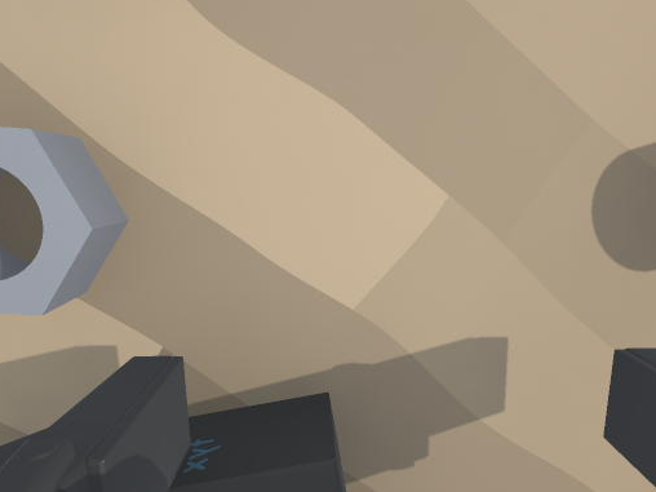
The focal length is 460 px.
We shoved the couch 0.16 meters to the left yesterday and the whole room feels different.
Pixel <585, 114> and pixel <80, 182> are 0.122 meters apart.
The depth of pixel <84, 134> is 0.112 meters.
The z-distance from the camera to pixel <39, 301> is 0.097 meters.
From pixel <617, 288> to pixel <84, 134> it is 0.144 meters.
